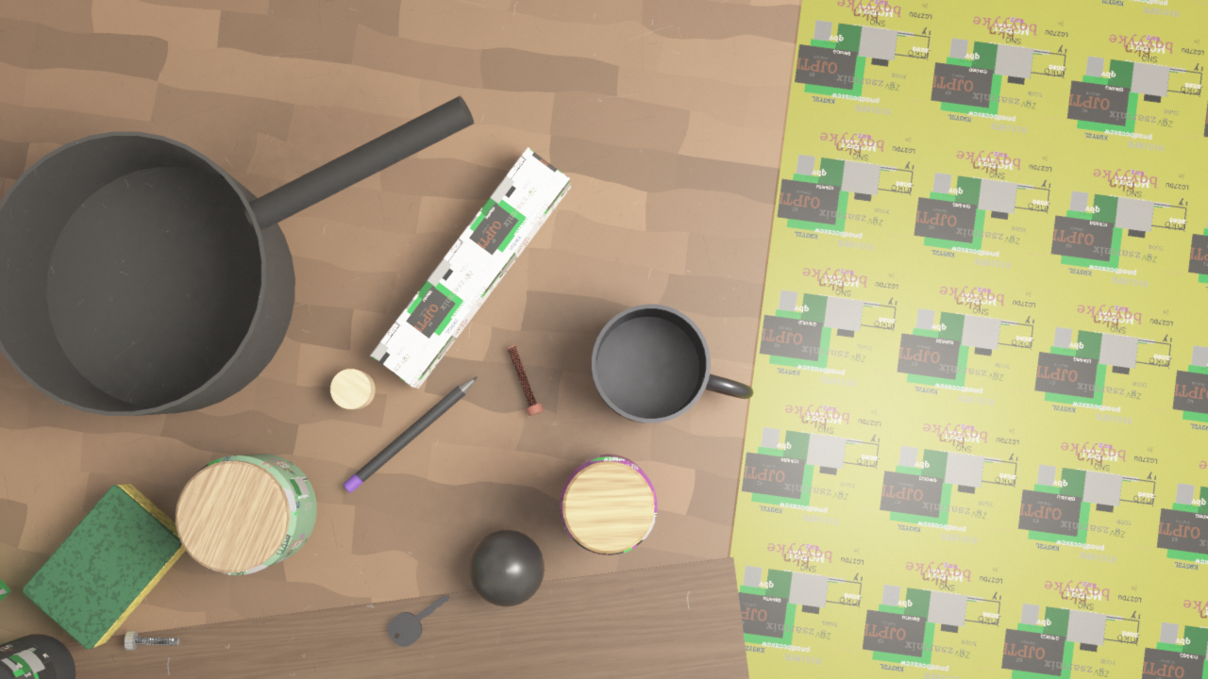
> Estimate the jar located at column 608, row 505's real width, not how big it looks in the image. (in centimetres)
about 6.6 centimetres
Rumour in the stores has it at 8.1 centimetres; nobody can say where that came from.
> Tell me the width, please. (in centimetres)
about 6.6 centimetres
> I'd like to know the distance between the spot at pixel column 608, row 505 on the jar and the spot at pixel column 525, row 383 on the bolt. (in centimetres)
about 16.4 centimetres
